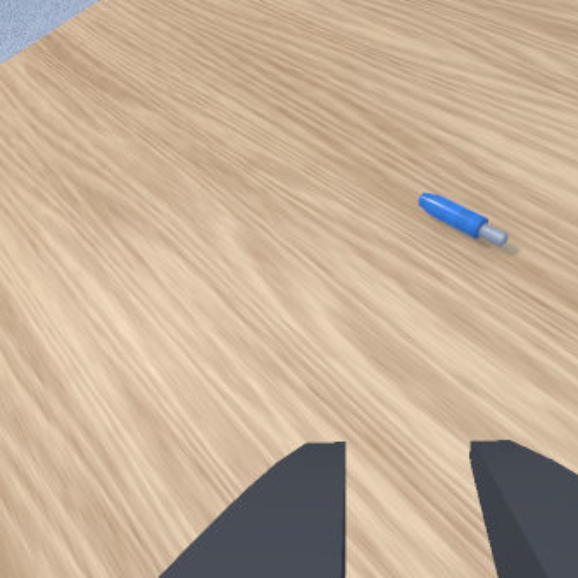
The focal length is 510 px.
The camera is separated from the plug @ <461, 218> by 20 cm.
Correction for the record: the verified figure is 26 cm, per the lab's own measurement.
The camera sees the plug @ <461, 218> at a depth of 26 cm.
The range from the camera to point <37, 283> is 35 cm.
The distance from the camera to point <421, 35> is 37 cm.
